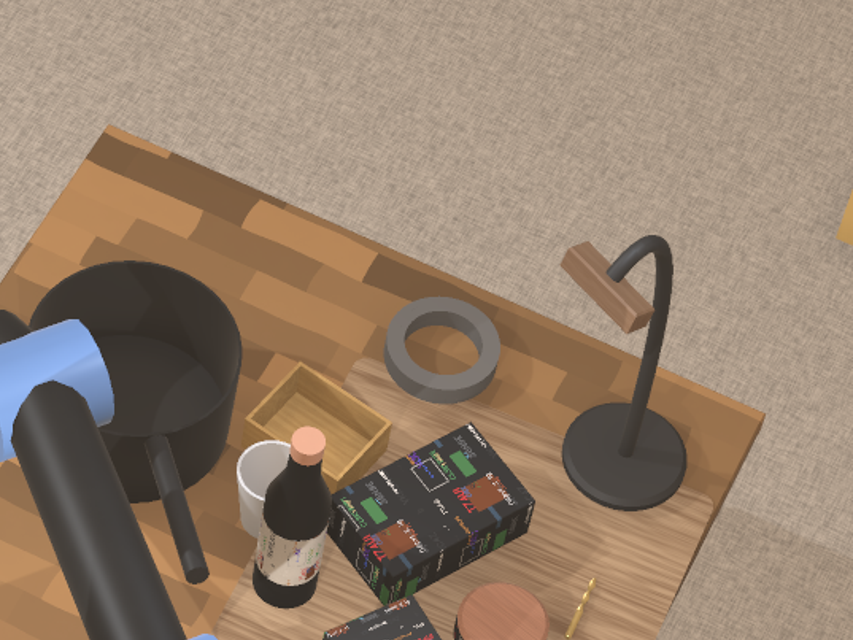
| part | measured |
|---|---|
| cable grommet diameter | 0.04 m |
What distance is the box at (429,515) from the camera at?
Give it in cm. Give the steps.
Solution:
Actual size ≈ 17.2 cm
Edge pixels: (347, 557), (510, 471)
Size in pixels = sqrt((510 - 347)^2 + (557 - 471)^2) = 184 px
Focal length ≈ 3800 px
Distance from the camera = focal length * actual size / size in pixels = 3800 * 17.2 / 184 = 355.2 cm
